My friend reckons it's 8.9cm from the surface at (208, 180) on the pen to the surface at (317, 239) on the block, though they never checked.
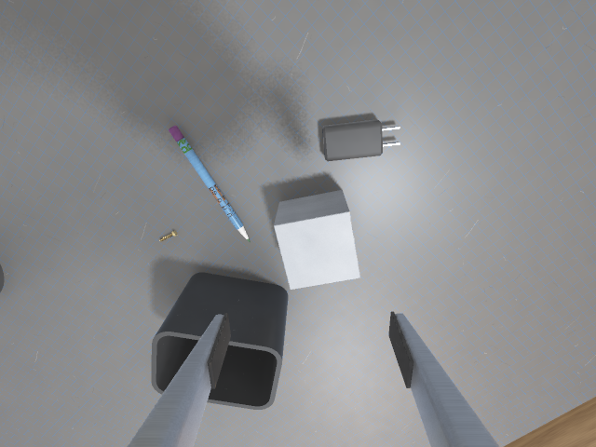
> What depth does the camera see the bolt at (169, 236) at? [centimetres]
about 32.2cm
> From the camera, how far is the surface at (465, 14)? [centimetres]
about 25.1cm
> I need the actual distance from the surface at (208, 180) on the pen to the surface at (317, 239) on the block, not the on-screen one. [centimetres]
about 11.3cm
